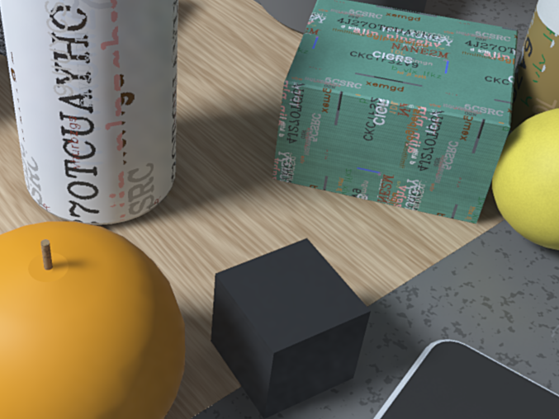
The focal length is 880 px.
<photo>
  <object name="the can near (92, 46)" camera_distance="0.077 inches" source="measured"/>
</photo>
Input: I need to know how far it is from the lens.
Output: 0.077 inches can't be right. It looks like about 11.8 inches.
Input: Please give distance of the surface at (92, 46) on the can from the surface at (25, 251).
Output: 3.3 inches
